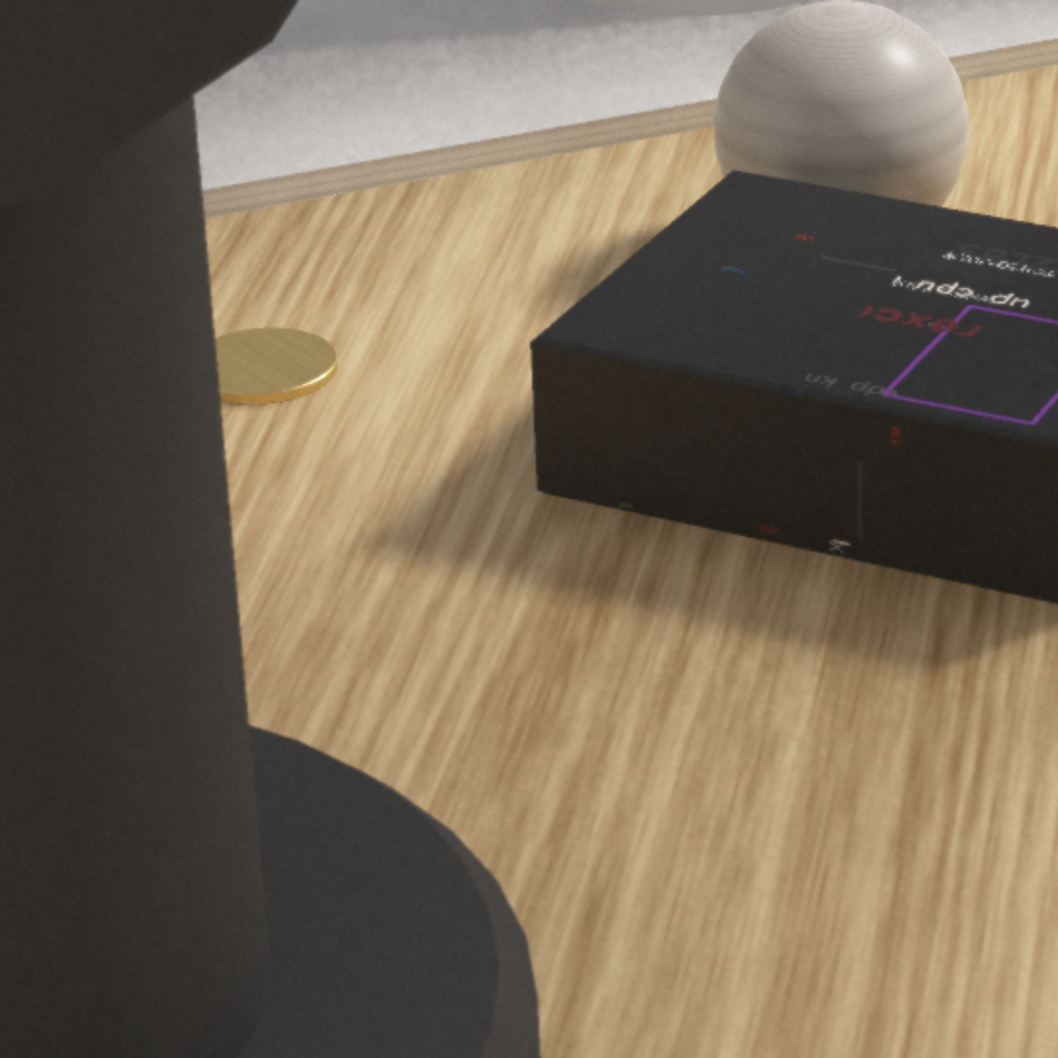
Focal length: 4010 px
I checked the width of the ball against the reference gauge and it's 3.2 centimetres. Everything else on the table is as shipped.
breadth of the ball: 3.2 centimetres
